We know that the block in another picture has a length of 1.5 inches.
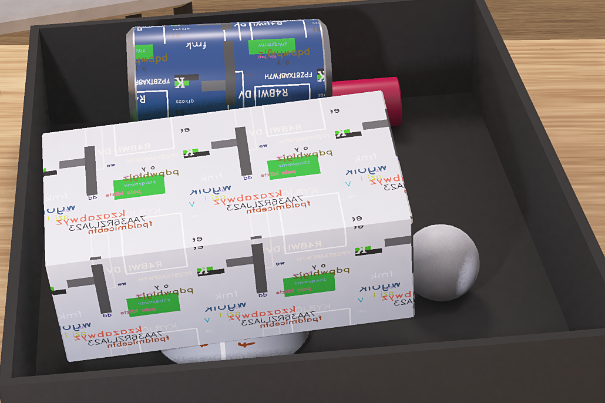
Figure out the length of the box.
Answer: About 7.1 inches, I think.
